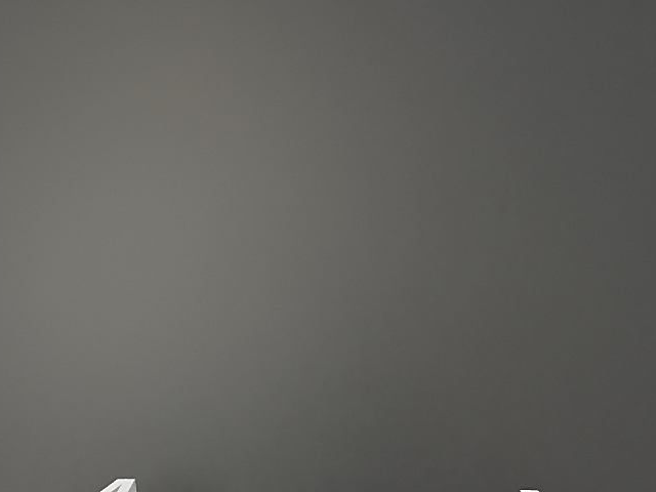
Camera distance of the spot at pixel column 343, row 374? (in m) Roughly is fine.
The spot at pixel column 343, row 374 has a depth from the camera of 0.15 meters.
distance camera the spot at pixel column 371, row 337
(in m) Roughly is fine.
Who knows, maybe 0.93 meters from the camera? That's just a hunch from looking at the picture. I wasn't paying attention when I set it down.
Measured from the camera, the spot at pixel column 371, row 337 is 0.16 meters away.
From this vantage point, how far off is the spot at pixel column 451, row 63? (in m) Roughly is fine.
The spot at pixel column 451, row 63 has a depth from the camera of 0.18 meters.
